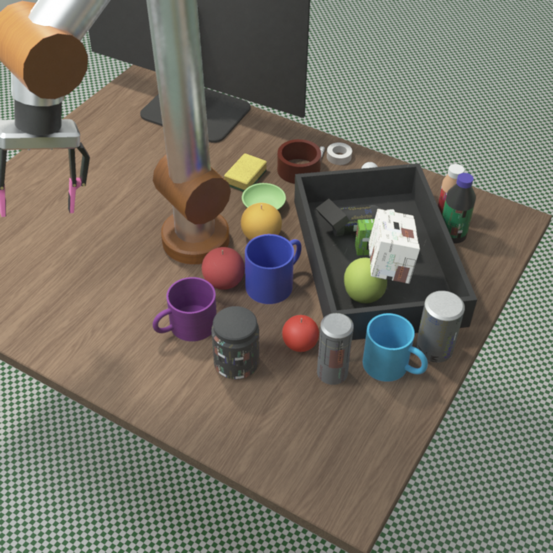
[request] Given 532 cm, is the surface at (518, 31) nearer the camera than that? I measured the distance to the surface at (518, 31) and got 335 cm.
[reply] Yes
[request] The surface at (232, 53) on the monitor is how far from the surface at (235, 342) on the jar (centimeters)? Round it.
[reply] 64 cm
